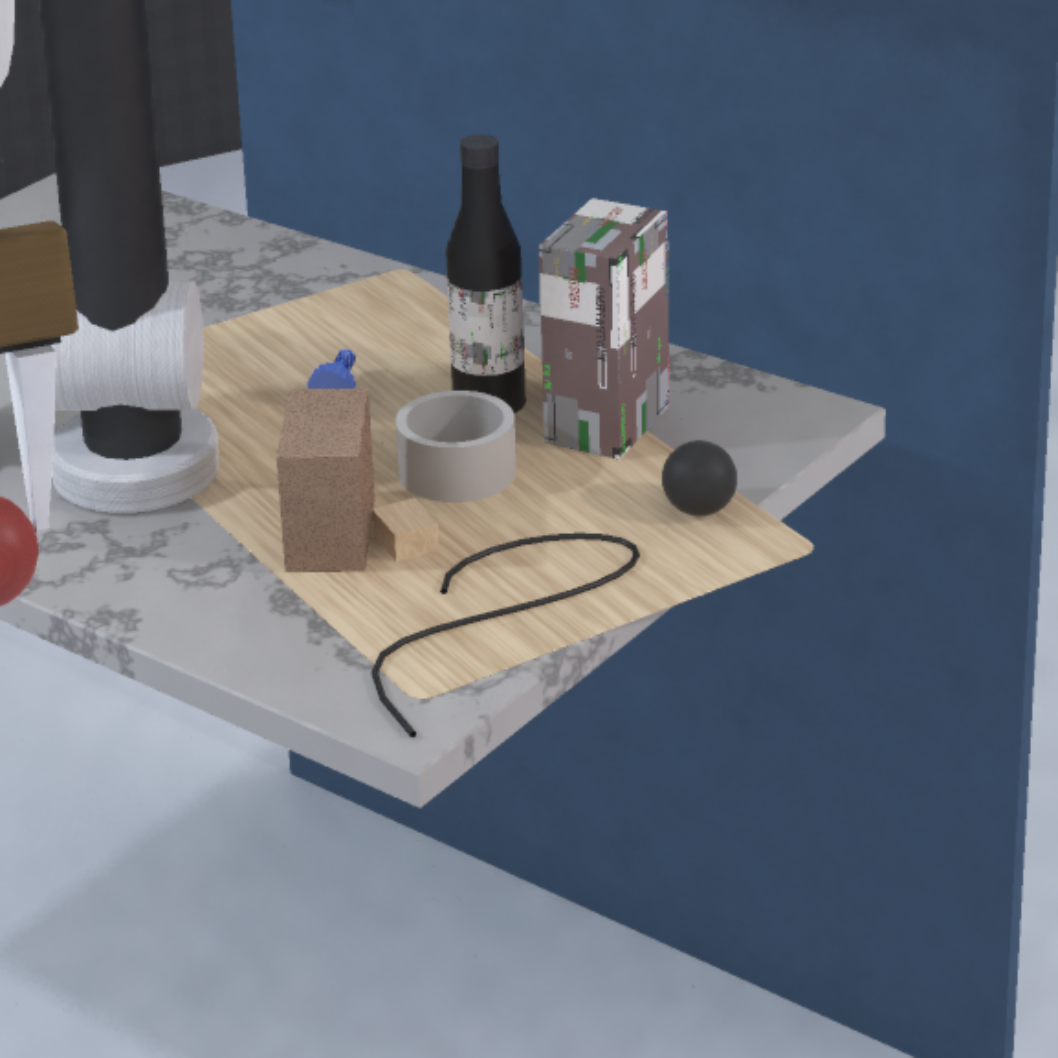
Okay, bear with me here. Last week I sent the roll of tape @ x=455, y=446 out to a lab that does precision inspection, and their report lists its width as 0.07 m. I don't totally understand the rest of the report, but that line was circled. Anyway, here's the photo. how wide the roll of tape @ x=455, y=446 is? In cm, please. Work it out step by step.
True span ≈ 7.0 cm (given)
There's nothing to calculate: the width is 7.0 cm.
